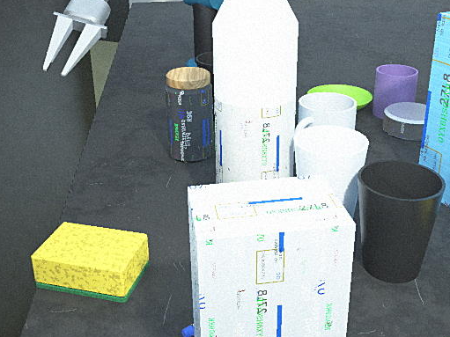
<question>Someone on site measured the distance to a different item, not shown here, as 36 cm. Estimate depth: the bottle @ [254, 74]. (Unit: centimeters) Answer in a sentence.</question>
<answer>Along the camera's viewing axis, the bottle @ [254, 74] is 55.2 cm out.</answer>
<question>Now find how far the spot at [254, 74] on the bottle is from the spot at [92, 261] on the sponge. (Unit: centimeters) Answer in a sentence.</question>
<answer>Measured in 3D, the distance from the spot at [92, 261] on the sponge to the spot at [254, 74] on the bottle is 23.7 cm.</answer>
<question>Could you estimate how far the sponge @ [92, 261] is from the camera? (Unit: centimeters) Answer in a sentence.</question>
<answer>The z-distance from the camera to the sponge @ [92, 261] is 52.6 cm.</answer>
